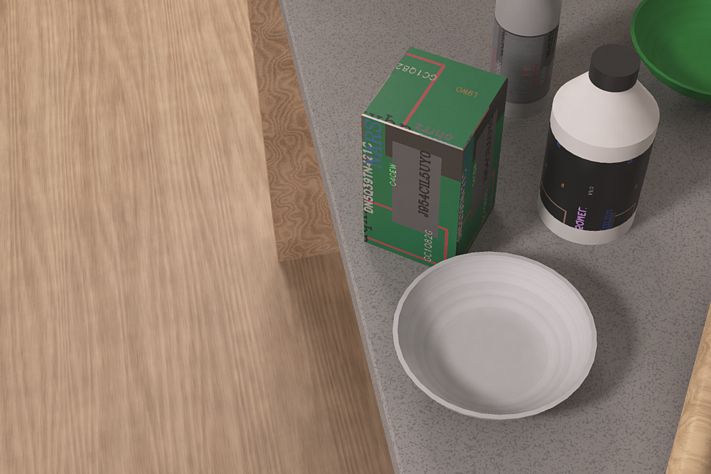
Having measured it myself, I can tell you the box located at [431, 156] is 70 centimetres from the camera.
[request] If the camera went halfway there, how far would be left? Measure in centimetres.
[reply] 35 centimetres
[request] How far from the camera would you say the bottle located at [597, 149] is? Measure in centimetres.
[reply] ~72 centimetres
